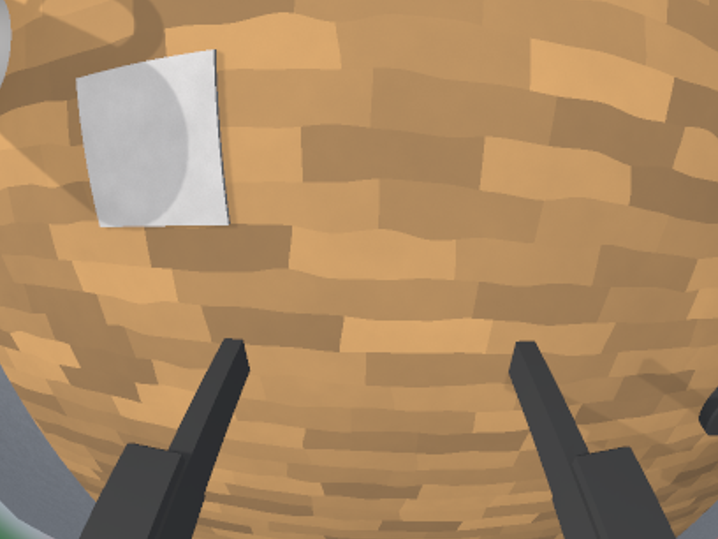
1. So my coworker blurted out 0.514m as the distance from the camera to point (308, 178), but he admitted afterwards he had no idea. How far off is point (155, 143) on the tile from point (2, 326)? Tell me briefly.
They're about 0.29m apart.
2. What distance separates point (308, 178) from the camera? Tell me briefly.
Estimated at 0.198m.
